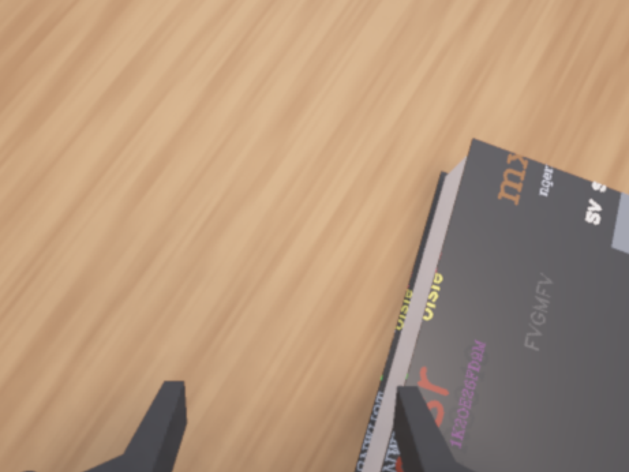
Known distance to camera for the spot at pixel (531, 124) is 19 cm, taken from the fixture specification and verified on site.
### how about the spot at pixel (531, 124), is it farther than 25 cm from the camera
no

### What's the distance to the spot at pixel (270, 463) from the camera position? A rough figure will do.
14 cm

